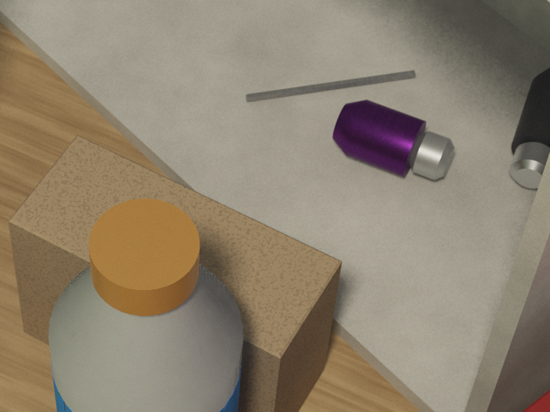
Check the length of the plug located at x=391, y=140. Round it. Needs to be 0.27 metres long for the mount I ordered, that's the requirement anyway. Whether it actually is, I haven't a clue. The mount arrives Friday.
0.05 metres
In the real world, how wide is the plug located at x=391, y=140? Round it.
0.02 metres
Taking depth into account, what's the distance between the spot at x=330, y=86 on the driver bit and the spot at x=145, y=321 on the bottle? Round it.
0.23 metres
